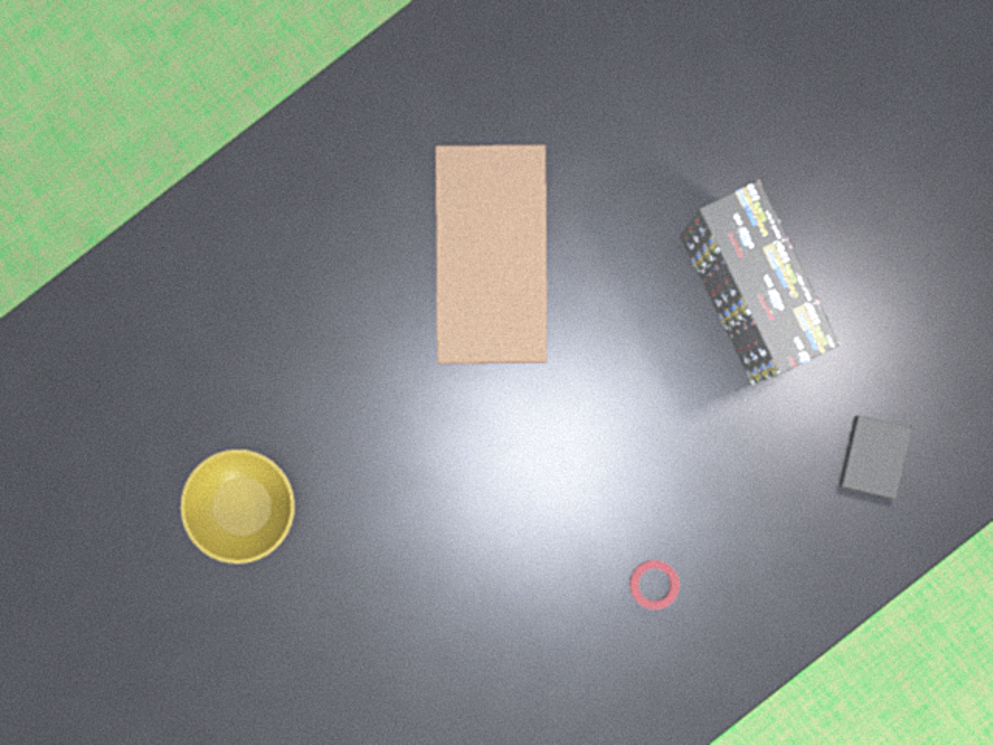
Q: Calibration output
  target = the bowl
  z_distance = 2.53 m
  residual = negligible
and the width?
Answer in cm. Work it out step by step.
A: Depth = 253.0 cm (as stated)
Endpoints: (198, 545), (277, 466)
Size in pixels = √((277 - 198)² + (545 - 466)²) = 112 px
Focal length ≈ 2140 px
True size = depth · size in pixels / focal length = 253.0 · 112 / 2140 = 13.2 cm
